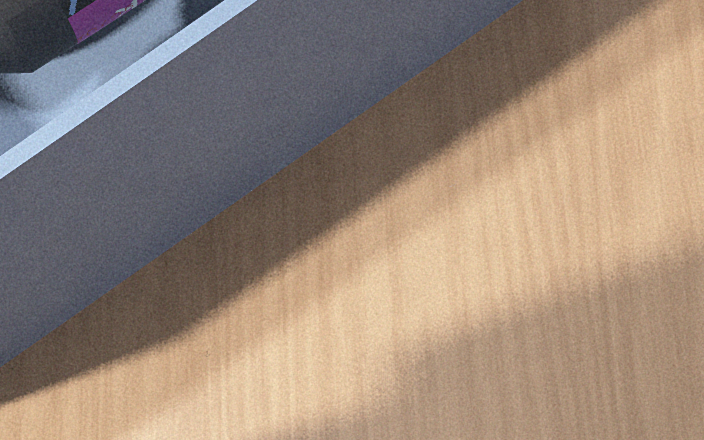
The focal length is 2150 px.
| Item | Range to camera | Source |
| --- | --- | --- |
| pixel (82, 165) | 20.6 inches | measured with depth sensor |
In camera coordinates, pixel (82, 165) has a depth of 20.6 inches.
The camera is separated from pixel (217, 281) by 21.9 inches.
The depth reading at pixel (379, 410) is 20.7 inches.
